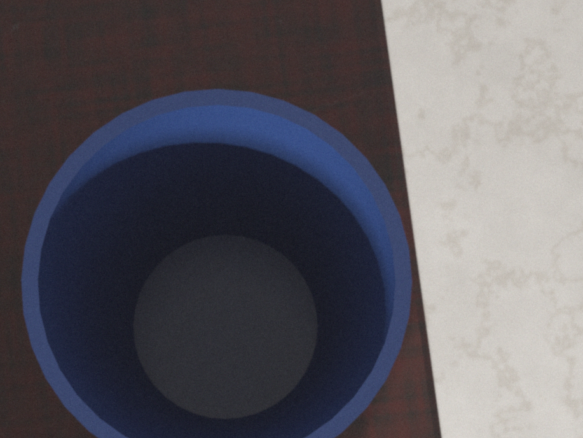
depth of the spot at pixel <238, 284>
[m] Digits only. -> 0.433
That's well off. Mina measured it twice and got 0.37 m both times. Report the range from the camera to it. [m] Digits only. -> 0.37
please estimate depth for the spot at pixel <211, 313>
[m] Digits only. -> 0.369
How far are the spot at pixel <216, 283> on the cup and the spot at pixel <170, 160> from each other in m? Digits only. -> 0.063
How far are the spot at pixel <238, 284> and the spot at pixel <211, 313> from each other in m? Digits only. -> 0.008
